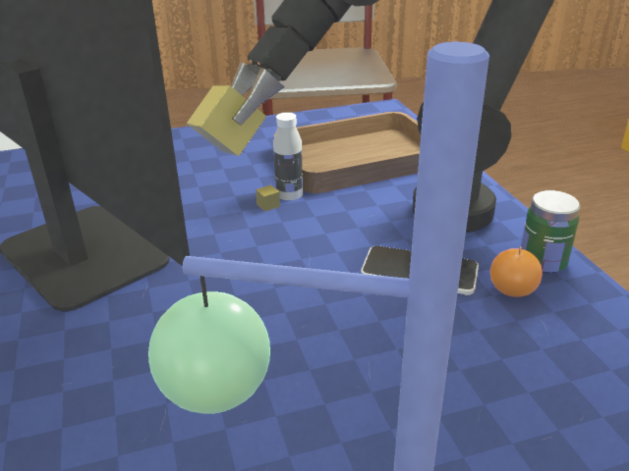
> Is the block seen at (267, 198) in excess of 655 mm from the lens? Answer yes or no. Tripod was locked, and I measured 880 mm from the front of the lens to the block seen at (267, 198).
yes
